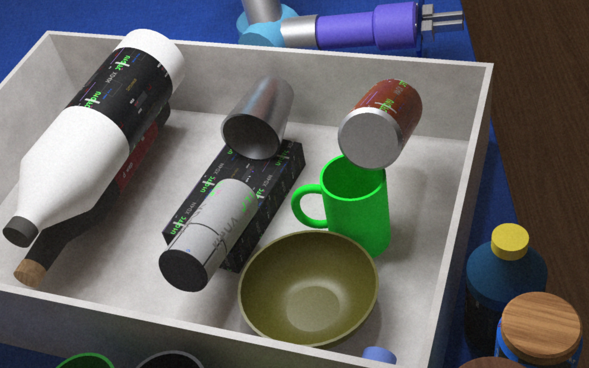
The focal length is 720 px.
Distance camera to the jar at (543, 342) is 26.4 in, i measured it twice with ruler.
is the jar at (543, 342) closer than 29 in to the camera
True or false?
true
